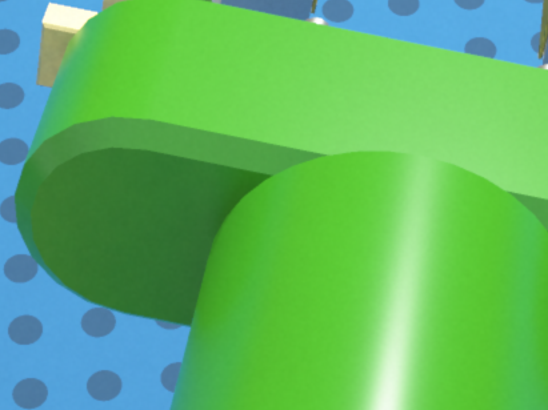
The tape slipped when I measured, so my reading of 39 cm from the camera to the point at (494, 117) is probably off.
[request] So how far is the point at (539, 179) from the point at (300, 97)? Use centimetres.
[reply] 3.4
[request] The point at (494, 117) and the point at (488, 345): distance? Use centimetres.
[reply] 5.2
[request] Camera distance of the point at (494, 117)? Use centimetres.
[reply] 33.4
